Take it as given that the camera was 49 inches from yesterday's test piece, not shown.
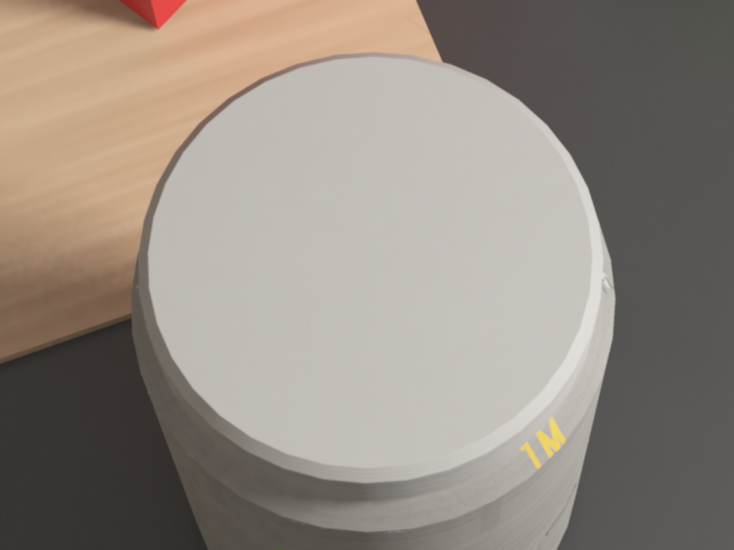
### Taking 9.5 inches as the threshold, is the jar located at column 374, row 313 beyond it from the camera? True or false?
true

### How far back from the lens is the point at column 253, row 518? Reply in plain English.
Approximately 15.2 inches.

